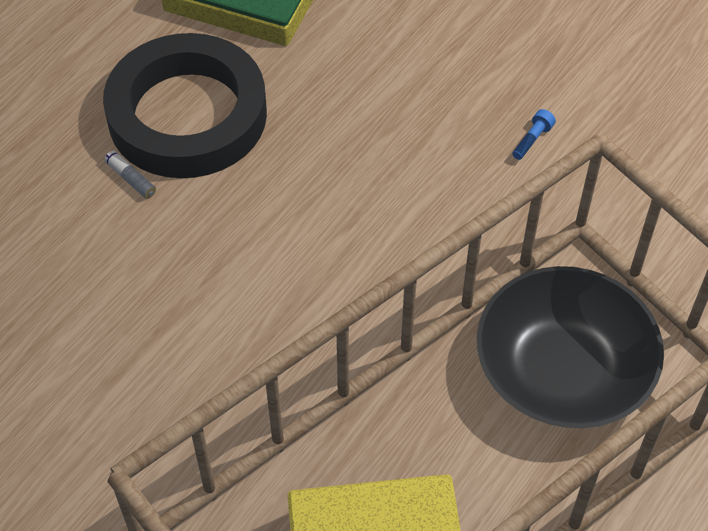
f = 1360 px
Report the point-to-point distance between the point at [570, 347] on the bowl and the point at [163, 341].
25.9 centimeters.
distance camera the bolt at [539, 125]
95.1 centimeters.
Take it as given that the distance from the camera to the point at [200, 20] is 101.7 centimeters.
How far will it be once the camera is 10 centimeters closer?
91.7 centimeters.
